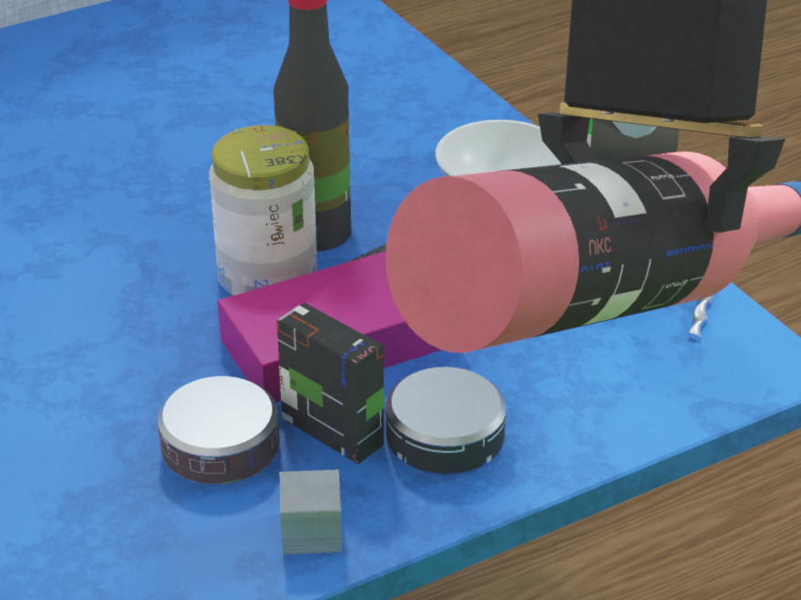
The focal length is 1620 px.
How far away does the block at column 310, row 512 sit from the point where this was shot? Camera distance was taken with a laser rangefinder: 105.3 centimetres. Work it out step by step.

Distance = 105.3 cm, as given
No estimate is needed, so the answer is 105.3 cm.
